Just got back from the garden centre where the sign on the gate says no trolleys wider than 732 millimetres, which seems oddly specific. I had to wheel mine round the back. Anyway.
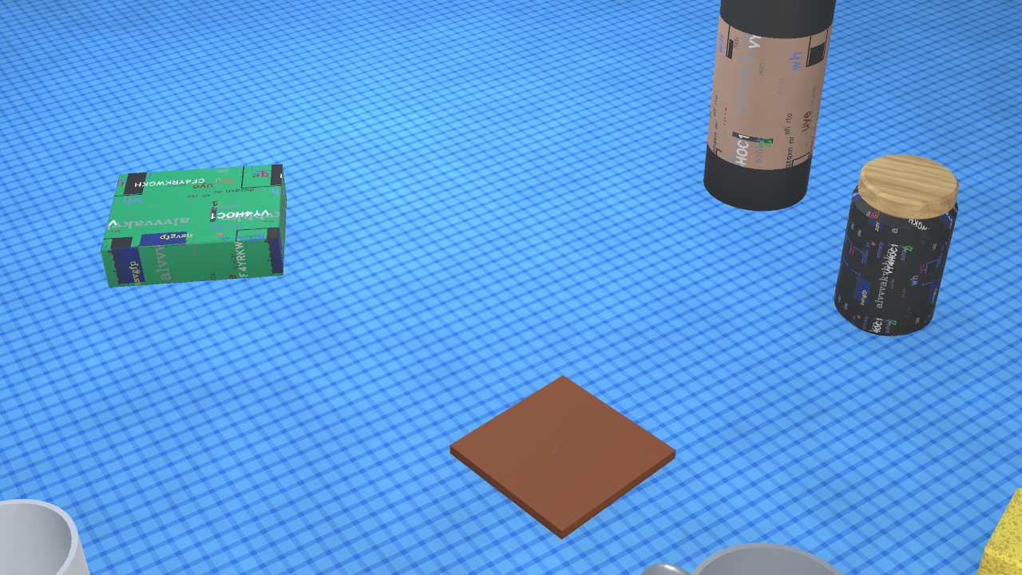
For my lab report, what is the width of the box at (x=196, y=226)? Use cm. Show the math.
Depth ≈ 98.7 cm
Edge pixels: (106, 231), (285, 220)
Span in the image = √((285 - 106)² + (231 - 220)²) = 179 px
Focal length ≈ 1280 px
Physical span = depth · span in the image / focal length = 98.7 · 179 / 1280 = 13.8 cm
